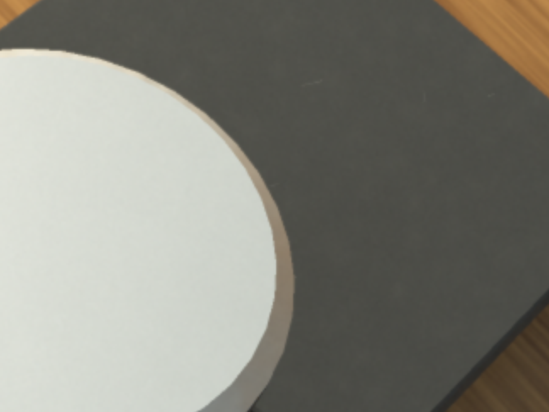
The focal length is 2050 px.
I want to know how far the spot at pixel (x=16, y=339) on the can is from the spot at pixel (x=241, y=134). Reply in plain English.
Roughly 0.135m.

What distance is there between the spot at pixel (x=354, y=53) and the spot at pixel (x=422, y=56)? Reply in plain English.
Close to 0.015m.

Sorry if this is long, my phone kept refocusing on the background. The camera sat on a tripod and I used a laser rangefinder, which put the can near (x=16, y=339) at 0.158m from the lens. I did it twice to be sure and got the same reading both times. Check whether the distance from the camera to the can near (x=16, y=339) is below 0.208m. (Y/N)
Y

